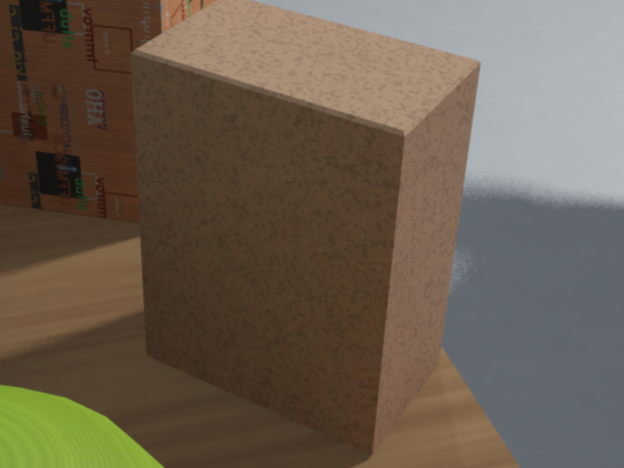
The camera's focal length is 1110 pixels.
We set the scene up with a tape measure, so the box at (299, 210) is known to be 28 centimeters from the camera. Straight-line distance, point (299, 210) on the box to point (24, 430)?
10.4 centimeters
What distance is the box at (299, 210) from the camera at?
28 centimeters from the camera.
